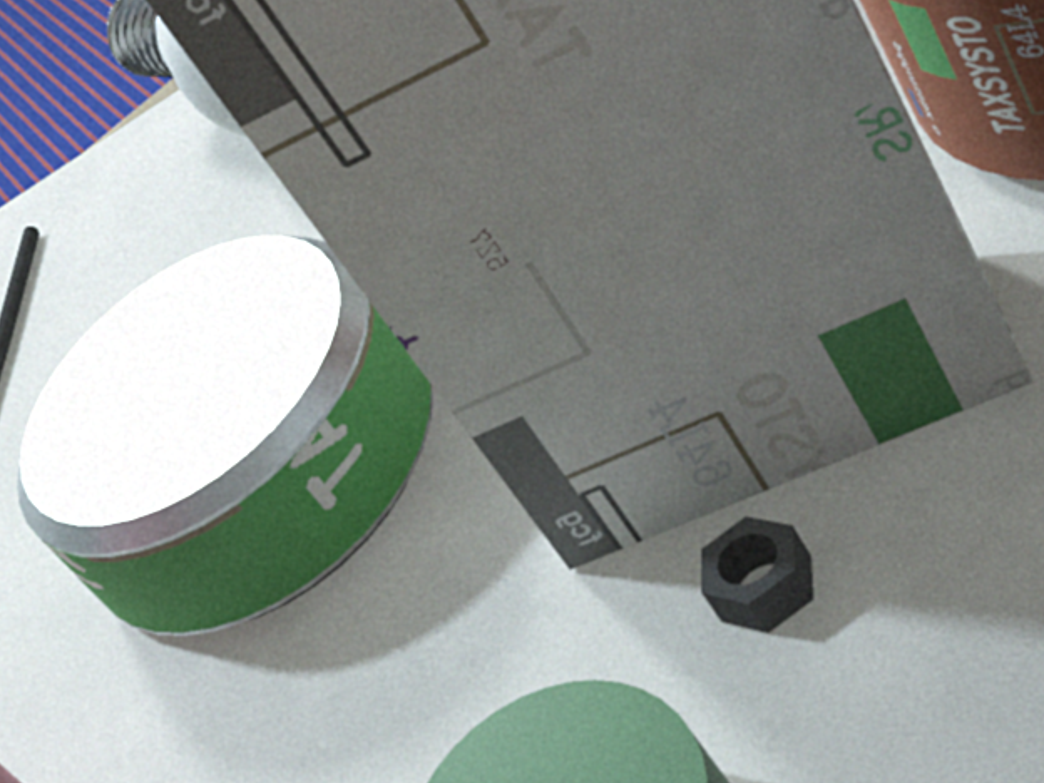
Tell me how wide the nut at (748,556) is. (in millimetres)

Roughly 18mm.

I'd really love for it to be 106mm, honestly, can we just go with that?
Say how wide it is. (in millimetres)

Roughly 18mm.

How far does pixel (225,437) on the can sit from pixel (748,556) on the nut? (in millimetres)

Roughly 103mm.

